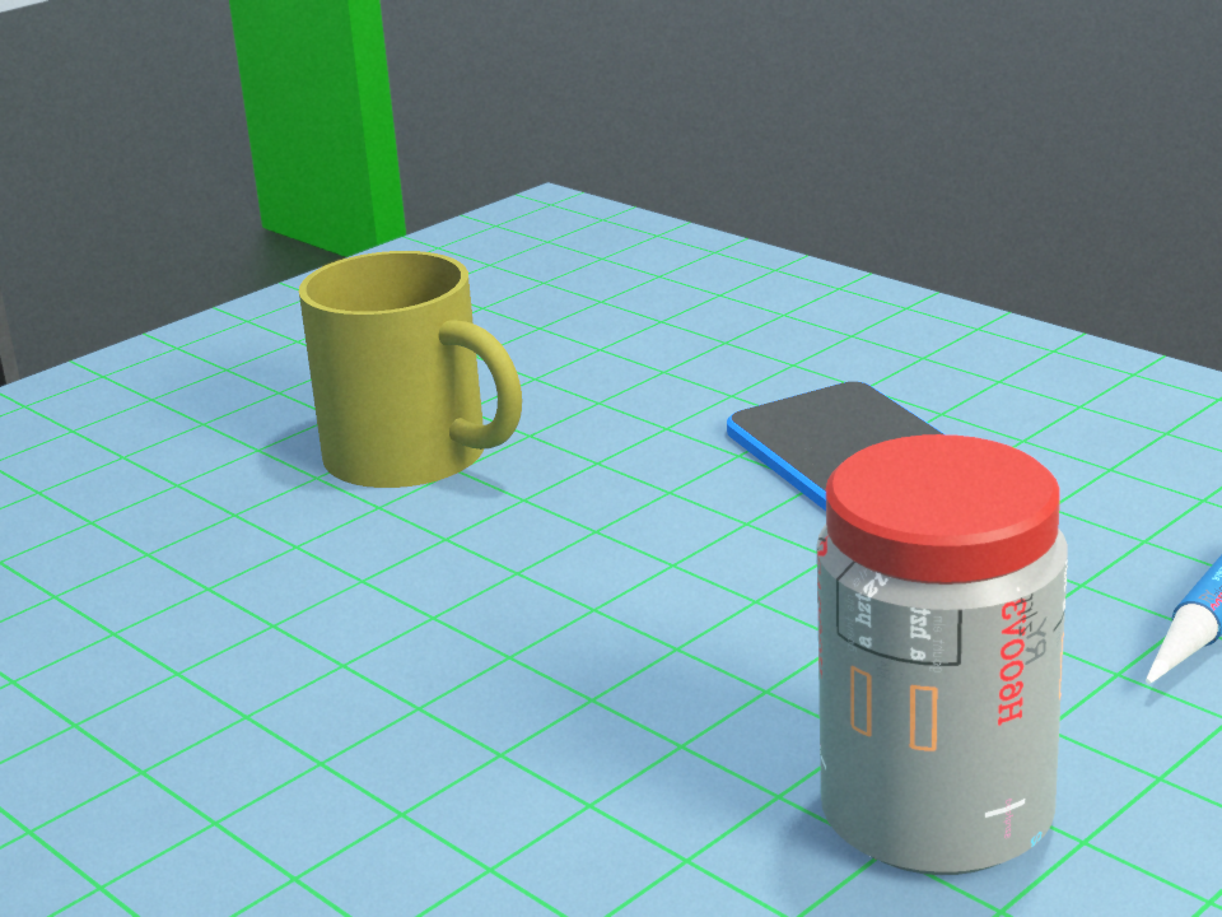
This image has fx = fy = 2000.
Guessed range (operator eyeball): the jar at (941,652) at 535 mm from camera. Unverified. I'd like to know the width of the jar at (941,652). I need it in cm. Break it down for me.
Distance ~ 56.6 cm
Edge pixels: (819, 654), (1062, 654)
Size in the image = 1062 - 819 = 243 px
True size = distance * size in the image / focal length = 56.6 * 243 / 2000 = 6.9 cm
